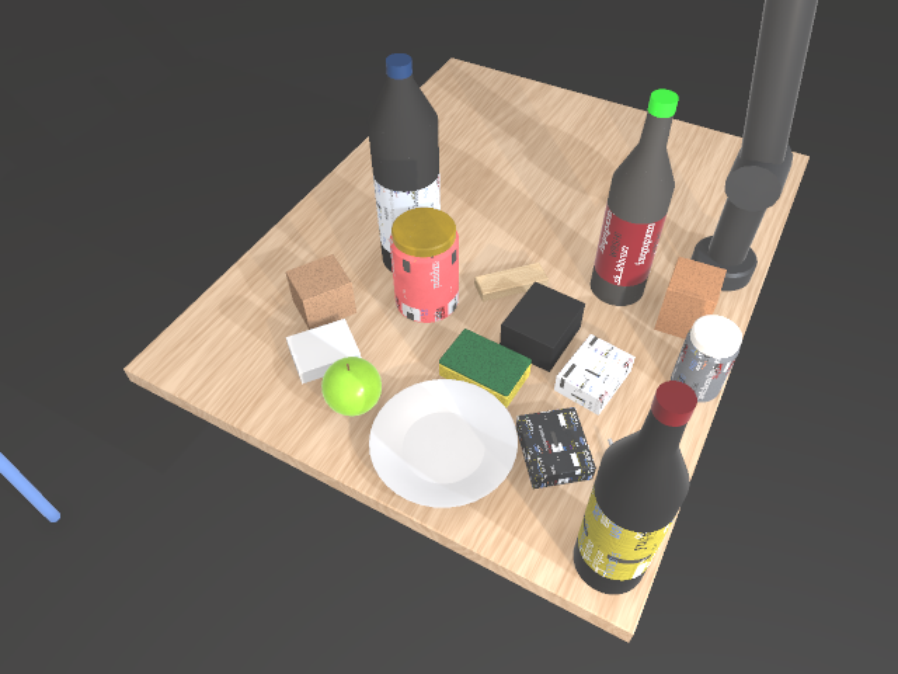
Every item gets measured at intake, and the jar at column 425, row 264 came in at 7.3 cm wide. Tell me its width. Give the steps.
Physical size = 7.3 cm (from the question)
Answer: 7.3 cm
